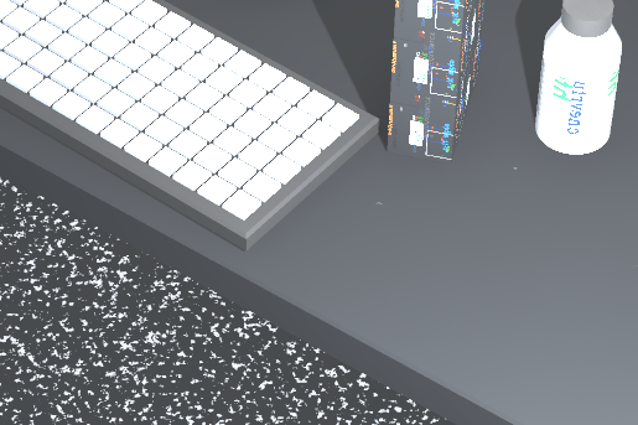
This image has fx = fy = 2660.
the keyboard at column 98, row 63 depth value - 1.64 meters
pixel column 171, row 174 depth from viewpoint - 1.58 meters
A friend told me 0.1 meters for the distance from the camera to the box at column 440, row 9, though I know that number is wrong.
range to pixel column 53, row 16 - 1.67 meters
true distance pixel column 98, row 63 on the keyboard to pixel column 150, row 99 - 0.05 meters
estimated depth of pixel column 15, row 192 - 2.66 meters
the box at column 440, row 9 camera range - 1.52 meters
